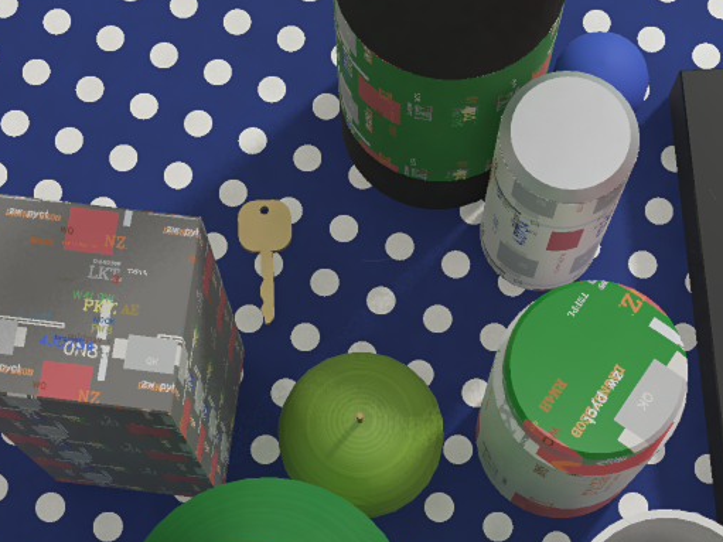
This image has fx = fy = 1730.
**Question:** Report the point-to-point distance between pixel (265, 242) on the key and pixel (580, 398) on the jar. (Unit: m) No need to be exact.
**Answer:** about 0.21 m

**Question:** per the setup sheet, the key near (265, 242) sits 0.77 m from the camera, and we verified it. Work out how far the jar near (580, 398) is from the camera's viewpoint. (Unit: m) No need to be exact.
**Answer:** about 0.61 m

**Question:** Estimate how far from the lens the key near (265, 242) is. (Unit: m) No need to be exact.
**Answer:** 0.77 m

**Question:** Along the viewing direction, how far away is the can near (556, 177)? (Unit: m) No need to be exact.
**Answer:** about 0.64 m

